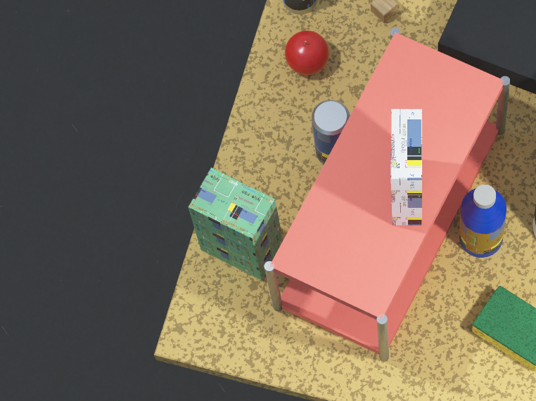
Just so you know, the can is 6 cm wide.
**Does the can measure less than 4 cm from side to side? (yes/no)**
no

